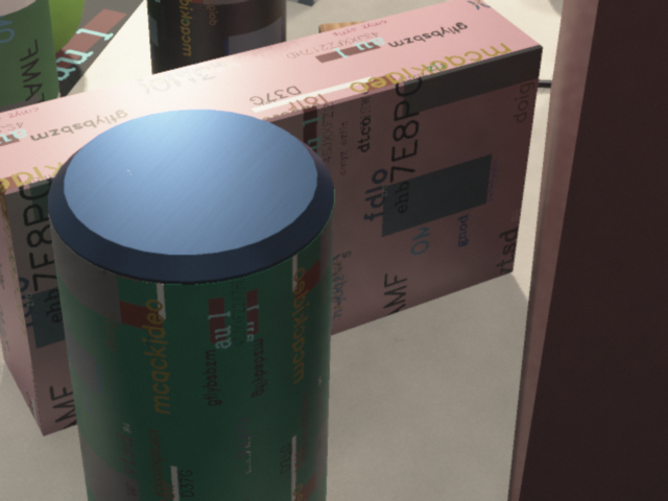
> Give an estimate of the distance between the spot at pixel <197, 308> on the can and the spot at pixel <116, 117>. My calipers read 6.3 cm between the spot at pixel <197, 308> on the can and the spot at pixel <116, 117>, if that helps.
6.3 cm.
